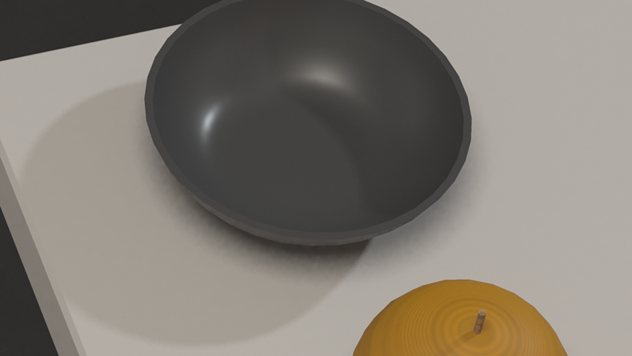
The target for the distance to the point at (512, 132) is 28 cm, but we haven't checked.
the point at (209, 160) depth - 97 cm.
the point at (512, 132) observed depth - 100.4 cm.
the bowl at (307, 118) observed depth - 99.1 cm.
